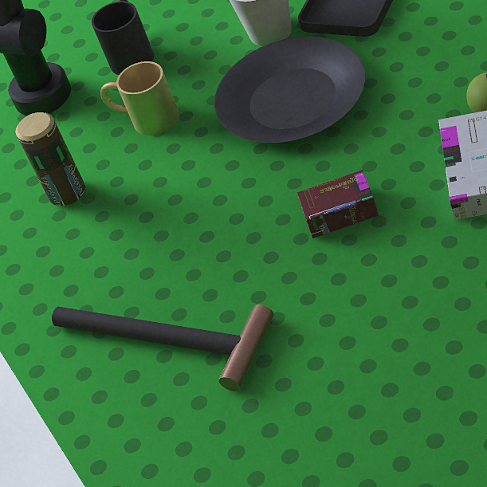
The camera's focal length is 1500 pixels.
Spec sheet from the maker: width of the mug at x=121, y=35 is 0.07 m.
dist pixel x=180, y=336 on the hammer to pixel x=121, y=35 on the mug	0.58 m
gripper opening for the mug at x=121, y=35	0.07 m
